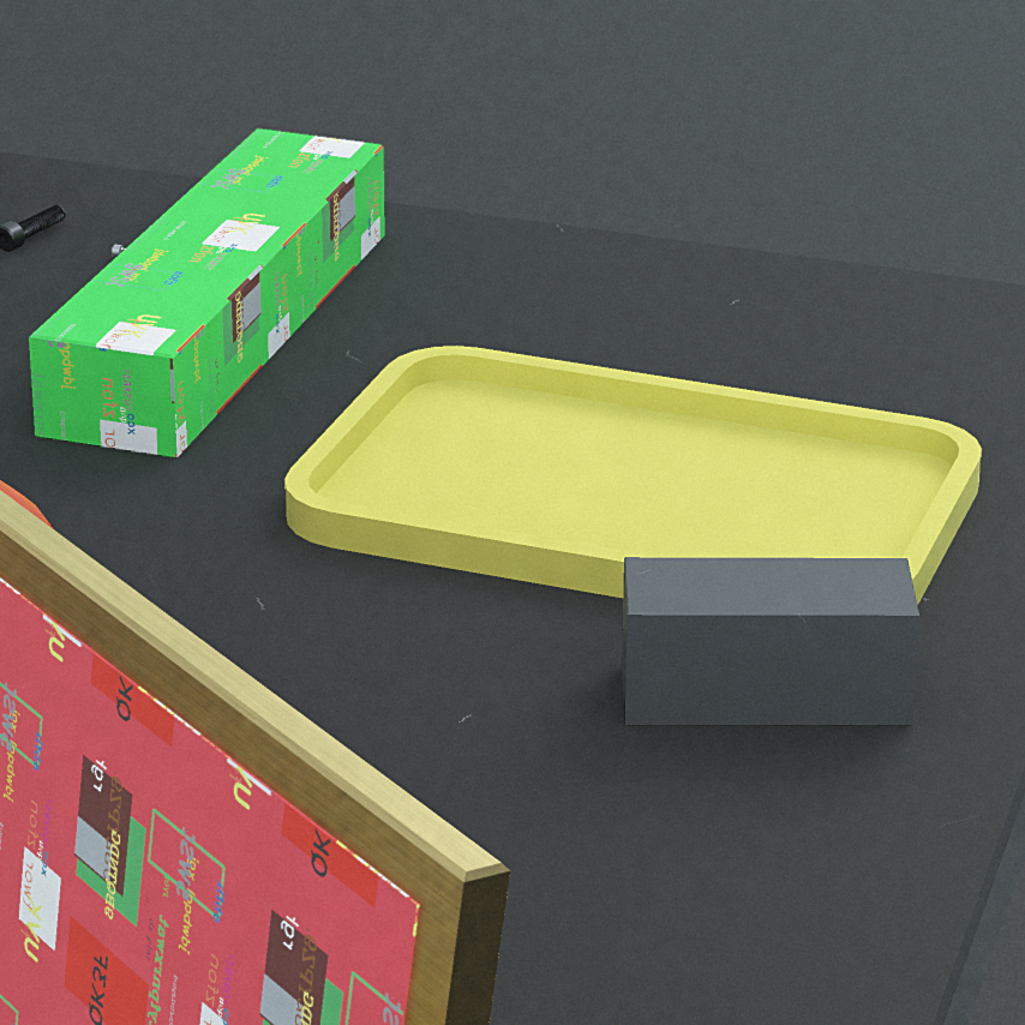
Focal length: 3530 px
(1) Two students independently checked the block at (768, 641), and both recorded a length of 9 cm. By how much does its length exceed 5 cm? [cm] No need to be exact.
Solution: 4 cm
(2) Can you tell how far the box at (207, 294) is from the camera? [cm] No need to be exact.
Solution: 127 cm
